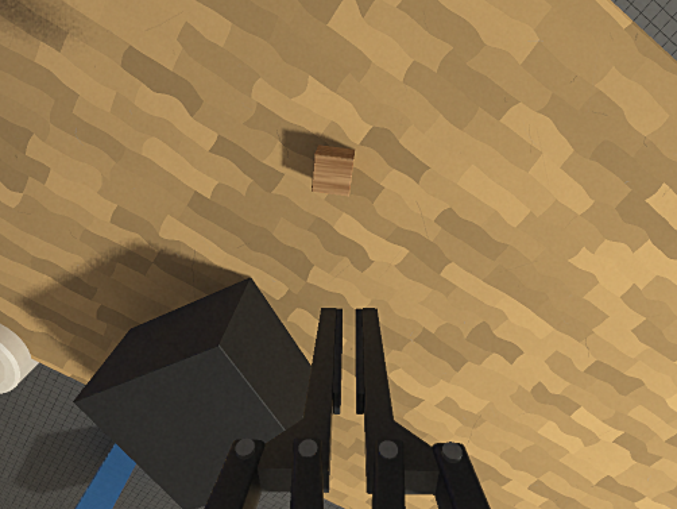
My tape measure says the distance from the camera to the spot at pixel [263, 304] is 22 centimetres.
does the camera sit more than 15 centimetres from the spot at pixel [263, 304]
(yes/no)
yes
